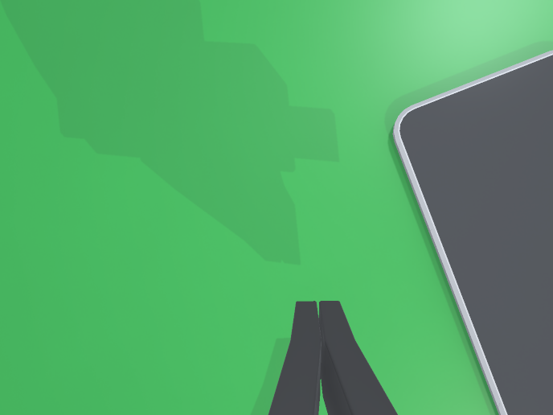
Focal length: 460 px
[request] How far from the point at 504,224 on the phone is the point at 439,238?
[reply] approximately 2.3 cm
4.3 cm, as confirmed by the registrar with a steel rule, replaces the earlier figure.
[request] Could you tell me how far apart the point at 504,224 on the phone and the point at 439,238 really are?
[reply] 4.3 cm
